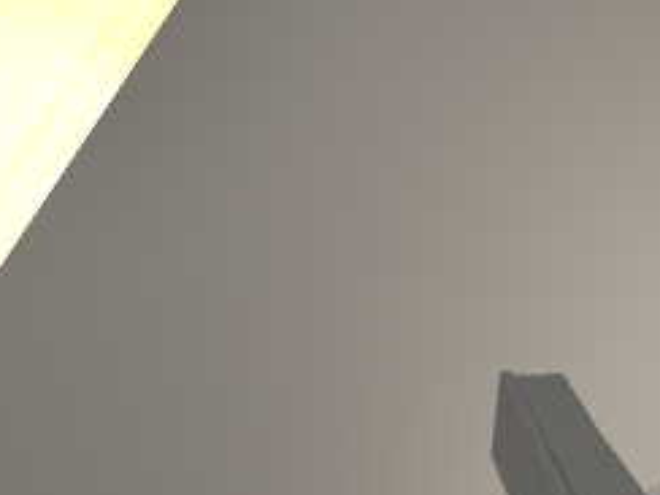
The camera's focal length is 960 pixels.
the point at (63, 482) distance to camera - 229 mm
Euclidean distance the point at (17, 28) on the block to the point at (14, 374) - 108 mm
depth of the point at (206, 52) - 182 mm
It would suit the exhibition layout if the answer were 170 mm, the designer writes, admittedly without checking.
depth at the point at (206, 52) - 182 mm
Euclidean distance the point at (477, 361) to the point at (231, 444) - 61 mm
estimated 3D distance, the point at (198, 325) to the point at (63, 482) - 55 mm
